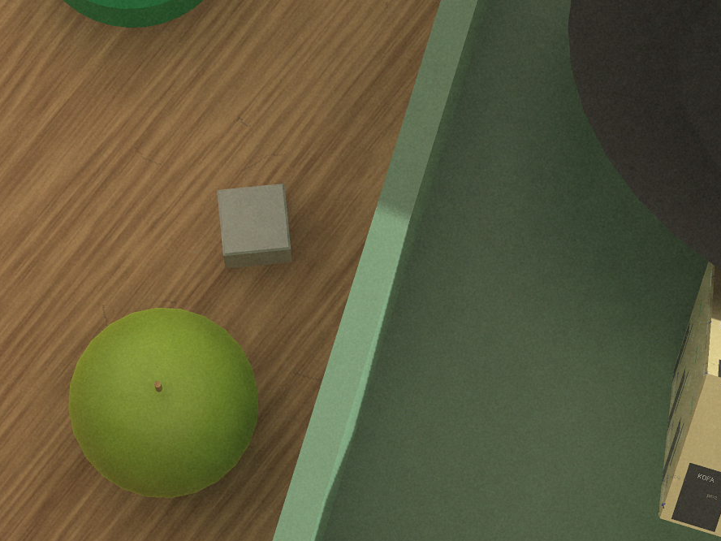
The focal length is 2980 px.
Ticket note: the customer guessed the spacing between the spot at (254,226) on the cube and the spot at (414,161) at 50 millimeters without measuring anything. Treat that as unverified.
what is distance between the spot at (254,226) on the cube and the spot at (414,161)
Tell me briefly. Straight line: 111 millimeters.
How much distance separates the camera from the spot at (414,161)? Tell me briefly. Maybe 1085 millimeters.
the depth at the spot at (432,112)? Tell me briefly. I'd say 1089 millimeters.
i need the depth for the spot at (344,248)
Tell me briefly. Roughly 1201 millimeters from the viewpoint.
